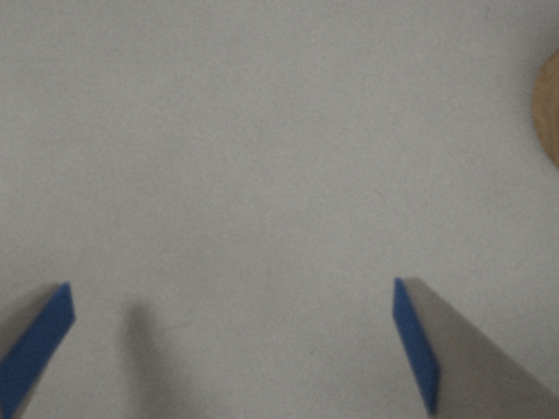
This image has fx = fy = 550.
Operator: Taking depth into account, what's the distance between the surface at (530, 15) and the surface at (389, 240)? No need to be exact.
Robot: about 8 centimetres
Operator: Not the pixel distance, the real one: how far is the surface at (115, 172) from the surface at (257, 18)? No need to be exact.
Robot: about 5 centimetres
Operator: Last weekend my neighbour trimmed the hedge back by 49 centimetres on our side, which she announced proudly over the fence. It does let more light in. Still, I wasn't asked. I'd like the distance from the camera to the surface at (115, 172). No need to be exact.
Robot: about 13 centimetres
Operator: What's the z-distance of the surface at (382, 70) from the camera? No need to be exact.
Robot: about 15 centimetres
